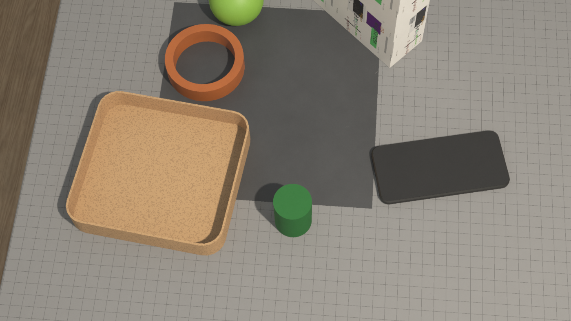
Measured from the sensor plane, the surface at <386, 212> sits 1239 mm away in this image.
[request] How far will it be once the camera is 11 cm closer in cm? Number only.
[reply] 112.9
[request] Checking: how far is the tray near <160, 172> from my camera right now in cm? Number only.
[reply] 126.6
